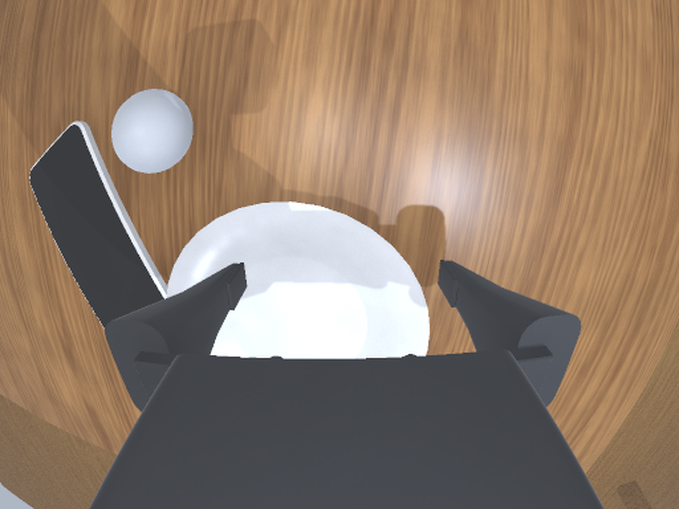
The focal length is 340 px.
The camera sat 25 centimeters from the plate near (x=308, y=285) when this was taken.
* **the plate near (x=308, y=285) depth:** 25 centimeters
